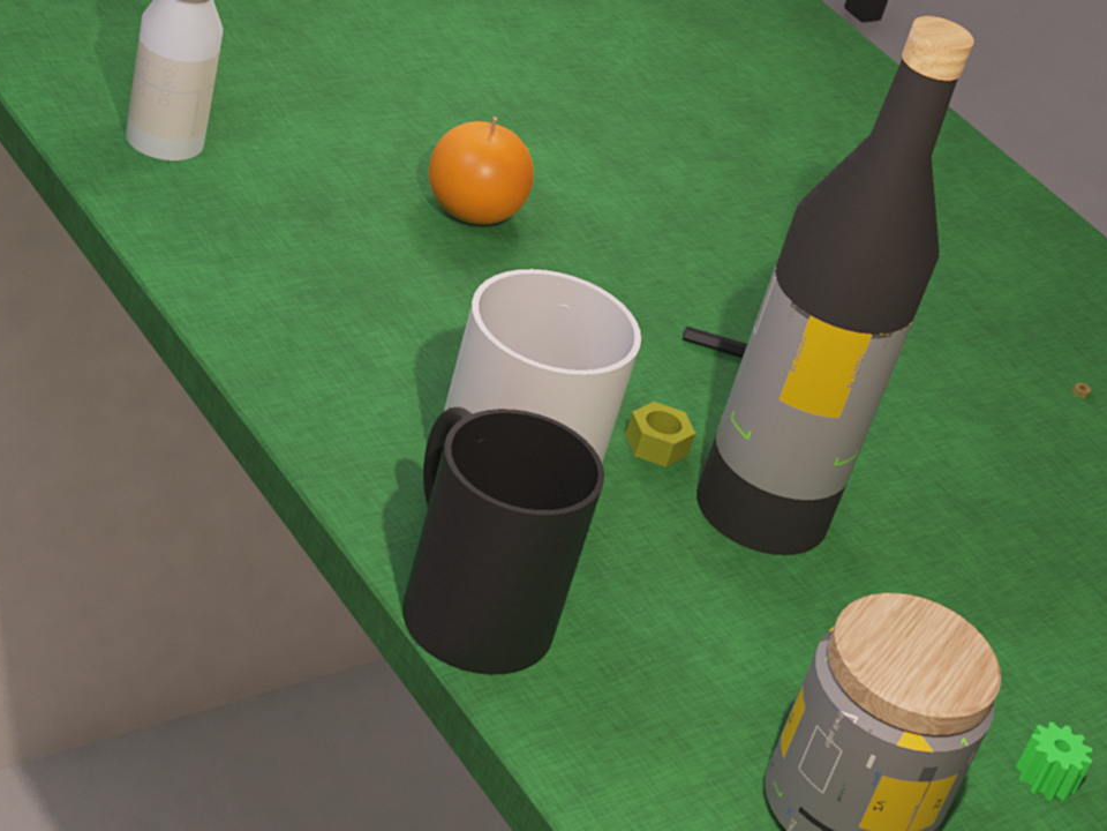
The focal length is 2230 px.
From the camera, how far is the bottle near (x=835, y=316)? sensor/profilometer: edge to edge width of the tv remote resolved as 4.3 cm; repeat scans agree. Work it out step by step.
Actual size ≈ 7.4 cm
Edges: (779, 259), (916, 309)
Size in pixels = √((916 − 779)² + (309 − 259)²) = 146 px
Distance = focal length × actual size / size in pixels = 2230 × 7.4 / 146 = 113.0 cm
